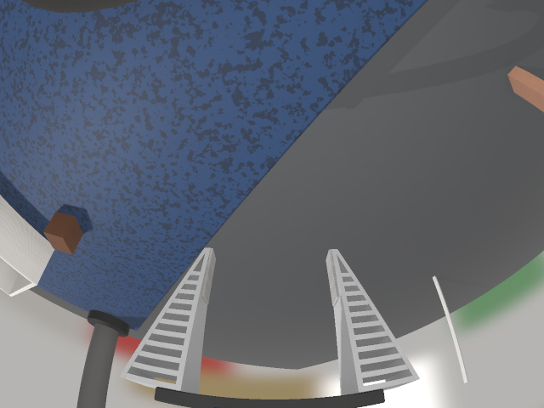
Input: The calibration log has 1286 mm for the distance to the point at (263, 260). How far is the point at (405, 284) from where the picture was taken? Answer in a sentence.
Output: It's 1561 mm away.
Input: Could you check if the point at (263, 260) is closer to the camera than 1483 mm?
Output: yep
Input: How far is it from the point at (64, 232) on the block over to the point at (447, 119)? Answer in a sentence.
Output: It comes to 1035 mm.
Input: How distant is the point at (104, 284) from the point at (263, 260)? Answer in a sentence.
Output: I get 1110 mm.
